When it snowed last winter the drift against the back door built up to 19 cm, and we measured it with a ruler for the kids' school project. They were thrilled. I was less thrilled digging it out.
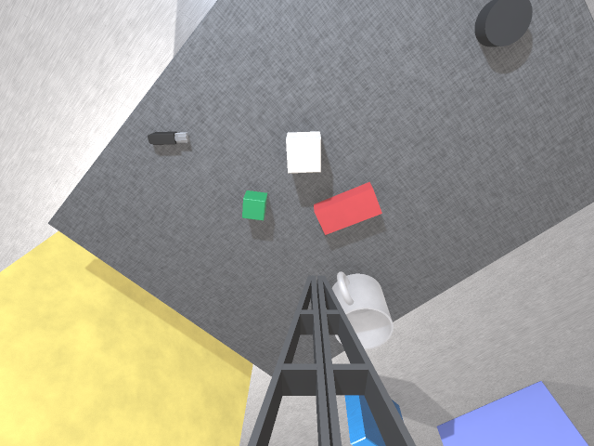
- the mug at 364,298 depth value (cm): 46.1
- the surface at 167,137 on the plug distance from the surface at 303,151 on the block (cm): 17.8
